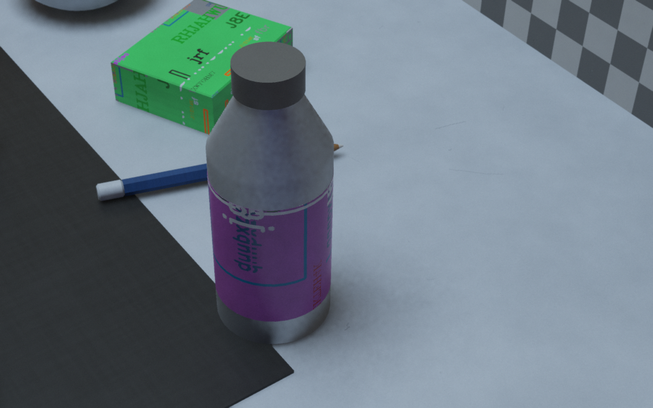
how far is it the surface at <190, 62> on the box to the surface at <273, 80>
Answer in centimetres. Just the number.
21.8

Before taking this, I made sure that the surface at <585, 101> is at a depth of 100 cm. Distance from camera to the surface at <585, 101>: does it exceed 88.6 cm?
yes

